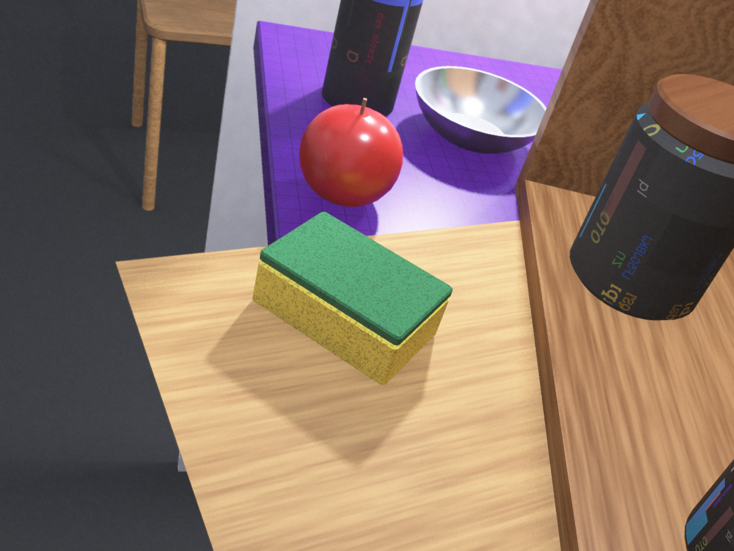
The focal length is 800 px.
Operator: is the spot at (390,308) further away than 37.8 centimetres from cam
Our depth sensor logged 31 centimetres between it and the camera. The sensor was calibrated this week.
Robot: no
